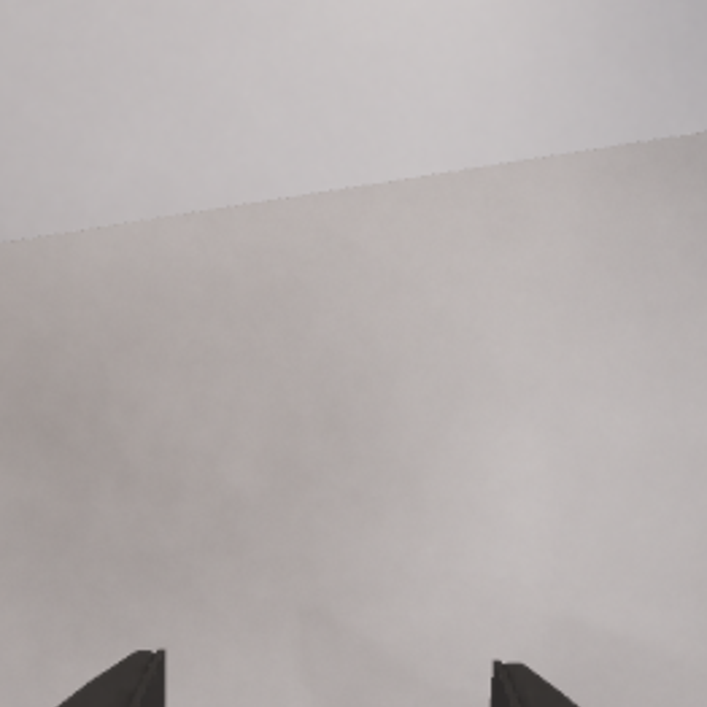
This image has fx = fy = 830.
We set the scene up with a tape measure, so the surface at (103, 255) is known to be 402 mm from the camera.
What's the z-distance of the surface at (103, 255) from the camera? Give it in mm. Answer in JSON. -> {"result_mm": 402}
